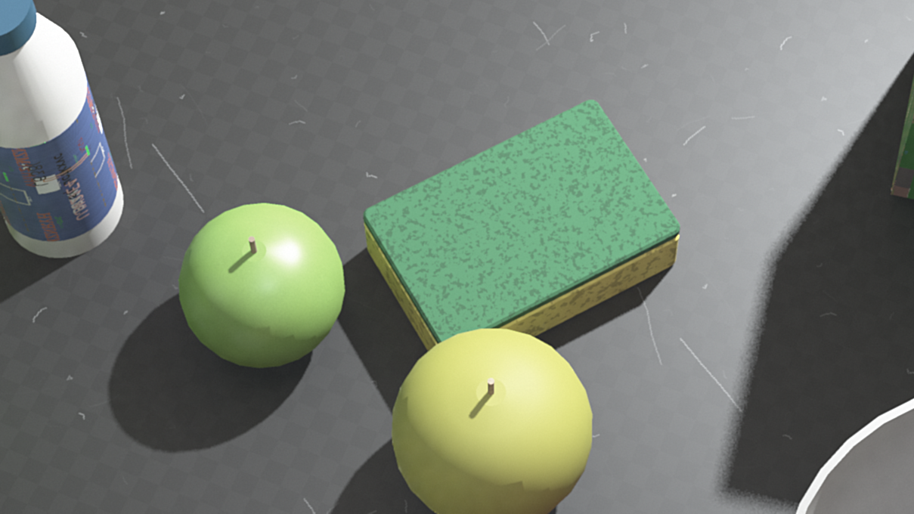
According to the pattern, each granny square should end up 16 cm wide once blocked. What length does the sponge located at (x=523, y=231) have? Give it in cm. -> 11.3
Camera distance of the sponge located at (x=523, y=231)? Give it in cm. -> 93.8
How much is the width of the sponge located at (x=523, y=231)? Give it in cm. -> 7.7
